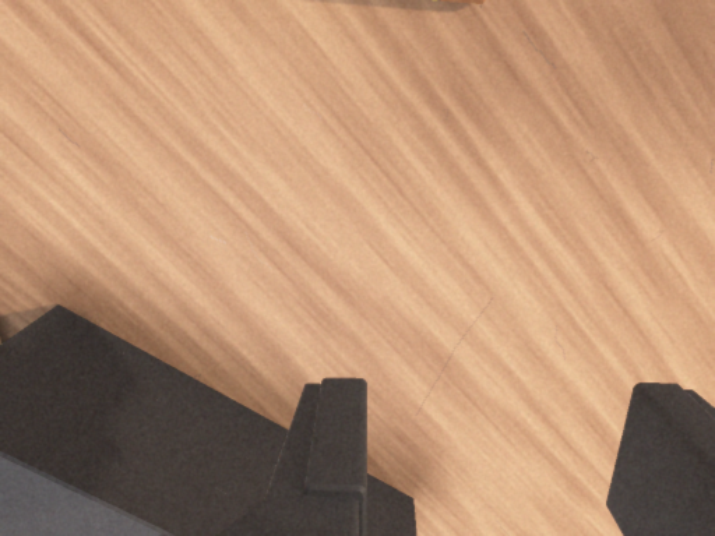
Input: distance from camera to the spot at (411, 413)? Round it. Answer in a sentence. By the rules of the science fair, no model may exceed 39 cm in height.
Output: The camera sees the spot at (411, 413) at a depth of 20 cm.
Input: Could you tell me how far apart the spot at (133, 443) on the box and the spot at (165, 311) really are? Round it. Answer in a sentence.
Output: The direct distance between the spot at (133, 443) on the box and the spot at (165, 311) works out to 5 cm.
